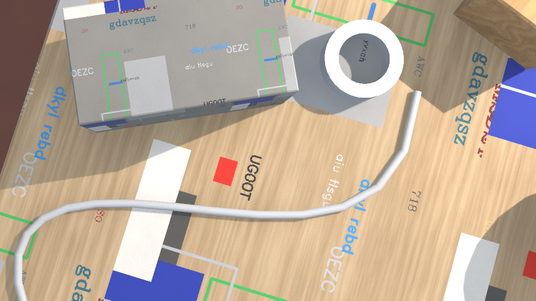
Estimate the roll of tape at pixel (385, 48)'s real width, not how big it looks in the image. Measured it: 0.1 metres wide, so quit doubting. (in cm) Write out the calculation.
True size ≈ 10.0 cm, as given
So the width is 10.0 cm.
